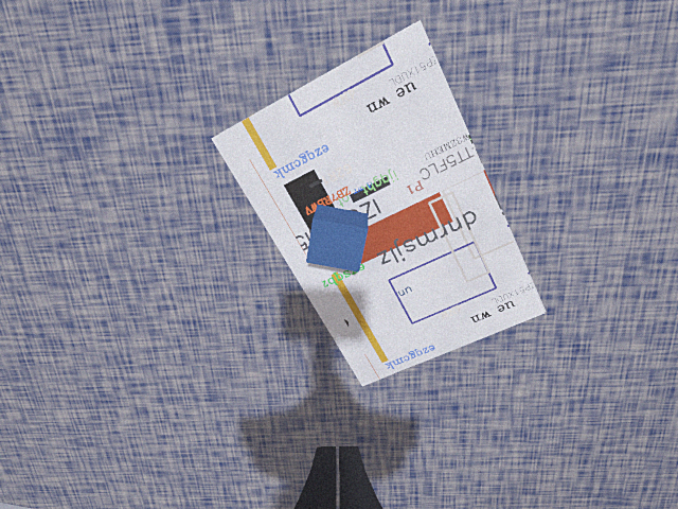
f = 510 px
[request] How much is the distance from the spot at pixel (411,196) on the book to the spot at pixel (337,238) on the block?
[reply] 1.9 in
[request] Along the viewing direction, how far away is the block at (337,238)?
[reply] 10.1 in
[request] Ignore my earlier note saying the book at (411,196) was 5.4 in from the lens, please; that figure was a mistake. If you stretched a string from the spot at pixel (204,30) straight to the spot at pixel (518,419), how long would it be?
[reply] 12 in
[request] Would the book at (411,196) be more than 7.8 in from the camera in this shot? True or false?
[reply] True
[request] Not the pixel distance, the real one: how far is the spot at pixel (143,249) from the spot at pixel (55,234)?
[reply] 2.1 in
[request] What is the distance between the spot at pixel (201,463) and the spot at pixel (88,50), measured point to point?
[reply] 11.1 in
